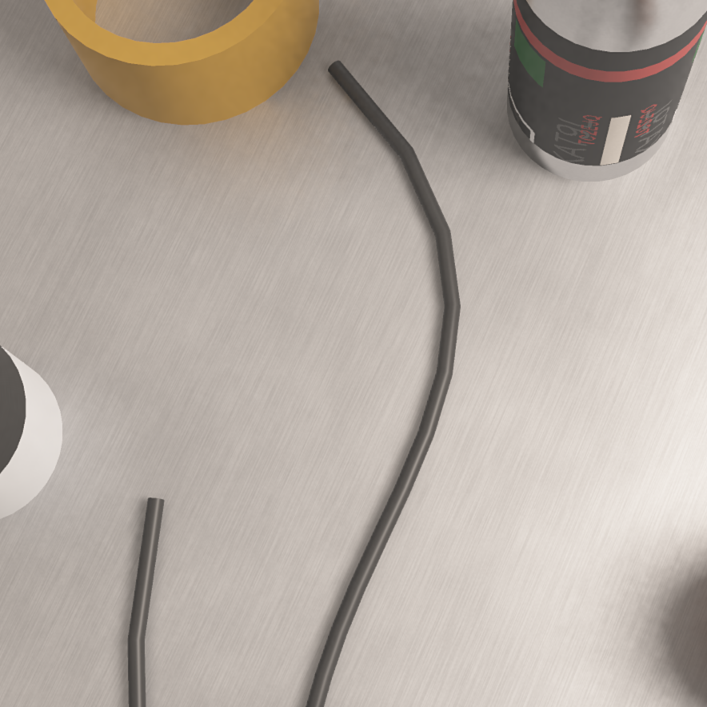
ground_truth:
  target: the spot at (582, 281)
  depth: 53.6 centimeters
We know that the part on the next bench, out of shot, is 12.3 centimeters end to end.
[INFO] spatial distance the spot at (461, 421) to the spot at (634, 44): 16.4 centimeters.
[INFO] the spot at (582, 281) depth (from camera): 53.6 centimeters.
